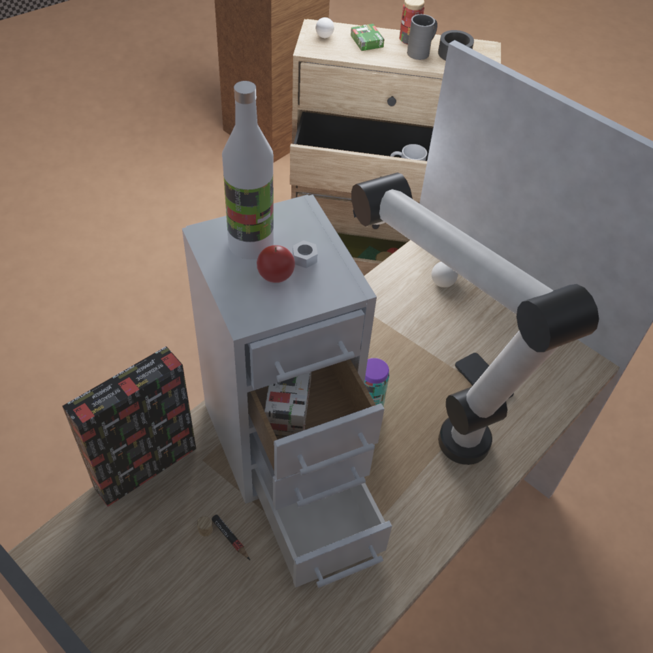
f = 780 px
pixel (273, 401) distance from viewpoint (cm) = 133.6
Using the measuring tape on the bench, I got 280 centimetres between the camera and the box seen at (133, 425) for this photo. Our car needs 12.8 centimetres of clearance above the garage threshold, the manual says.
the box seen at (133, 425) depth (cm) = 280
